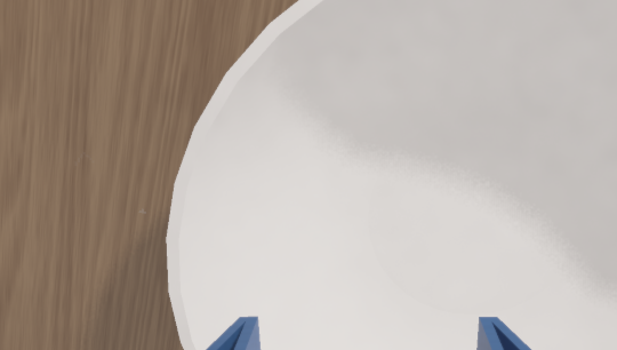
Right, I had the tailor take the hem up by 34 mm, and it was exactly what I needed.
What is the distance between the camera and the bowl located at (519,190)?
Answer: Looks like 169 mm.
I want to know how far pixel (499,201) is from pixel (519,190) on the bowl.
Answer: approx 7 mm
